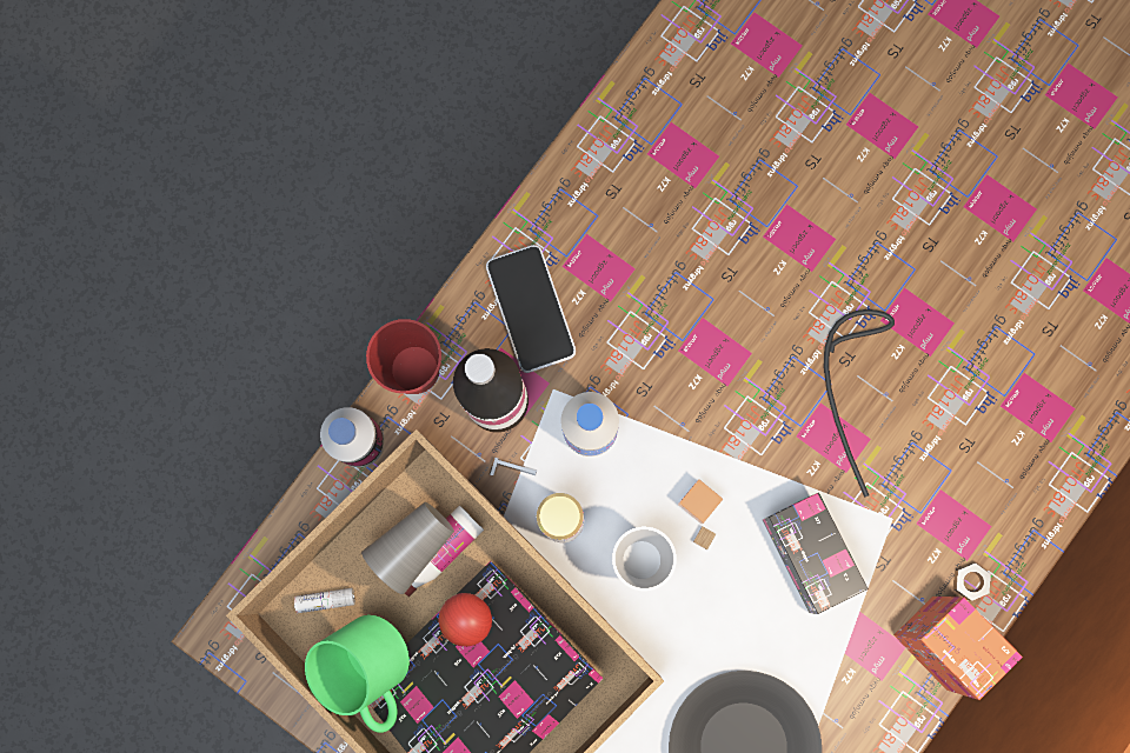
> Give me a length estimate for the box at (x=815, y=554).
0.12 metres
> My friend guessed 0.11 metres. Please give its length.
0.12 metres
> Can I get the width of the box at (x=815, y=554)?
0.07 metres
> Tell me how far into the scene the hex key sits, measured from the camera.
1.92 metres
